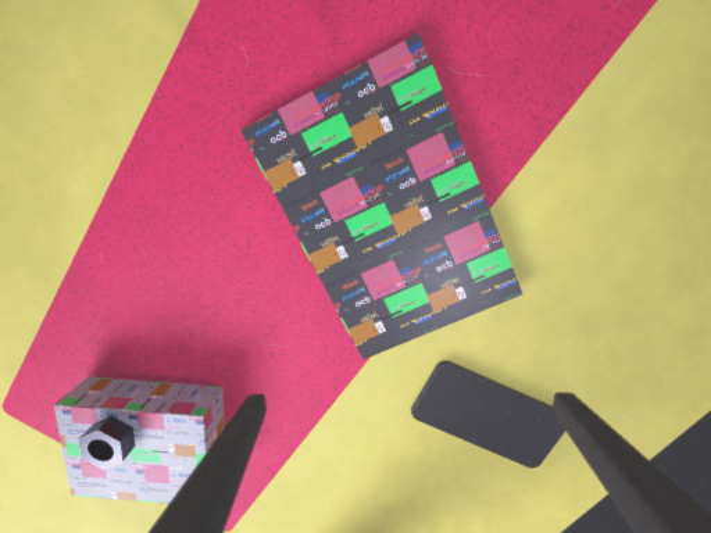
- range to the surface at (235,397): 17 in.
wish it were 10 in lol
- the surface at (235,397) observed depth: 17 in.
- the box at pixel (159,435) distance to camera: 15 in.
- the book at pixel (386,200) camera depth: 14 in.
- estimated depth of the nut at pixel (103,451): 15 in.
